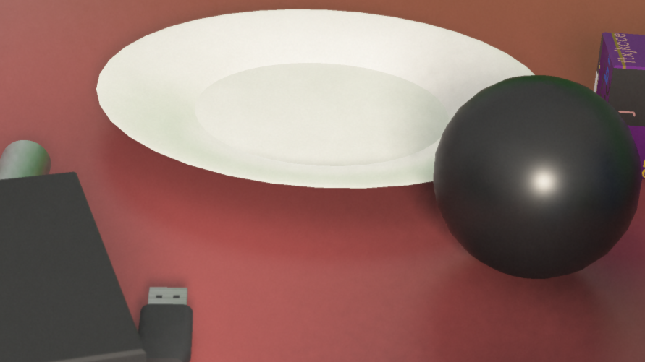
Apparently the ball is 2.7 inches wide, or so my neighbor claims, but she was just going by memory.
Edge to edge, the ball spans 2.5 inches.
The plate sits 21.8 inches from the camera.
